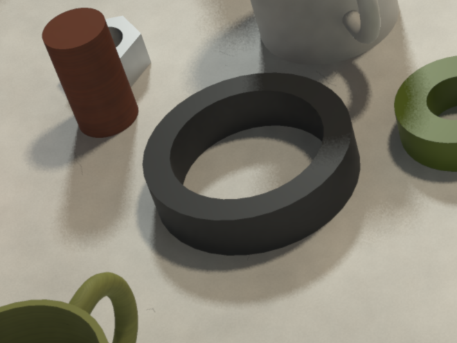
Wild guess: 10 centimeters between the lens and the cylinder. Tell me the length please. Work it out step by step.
Depth ~ 75.6 cm
Endpoints: (67, 11), (113, 134)
Size in the image = sqrt((113 - 67)**2 + (134 - 11)**2) = 131 px
Focal length ~ 1470 px
Real size = depth * size in the image / focal length = 75.6 * 131 / 1470 = 6.7 cm
